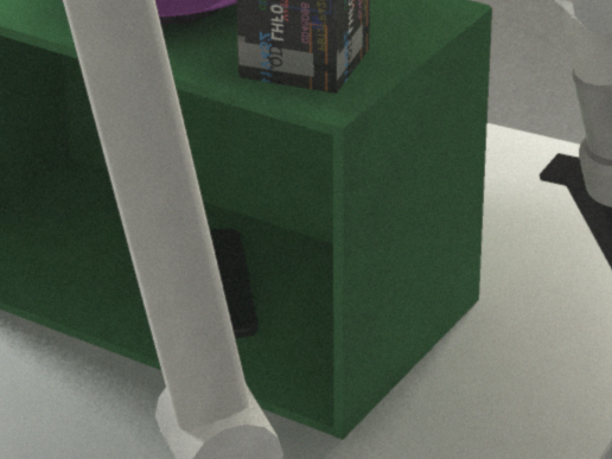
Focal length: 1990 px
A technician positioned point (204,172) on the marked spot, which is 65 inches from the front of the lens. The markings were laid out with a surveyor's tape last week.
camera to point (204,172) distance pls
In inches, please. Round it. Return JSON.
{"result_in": 65}

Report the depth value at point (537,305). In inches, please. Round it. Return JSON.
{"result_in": 61}

